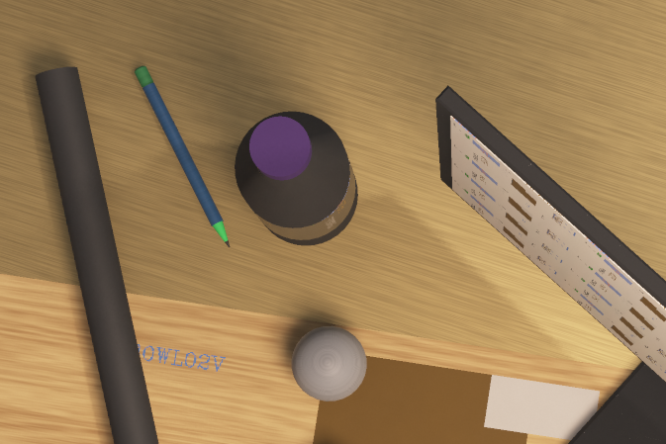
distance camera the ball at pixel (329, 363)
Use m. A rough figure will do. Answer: 1.5
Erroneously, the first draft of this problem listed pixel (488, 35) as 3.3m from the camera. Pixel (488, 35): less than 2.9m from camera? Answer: Yes.
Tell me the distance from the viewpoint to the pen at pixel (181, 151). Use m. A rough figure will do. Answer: 1.6
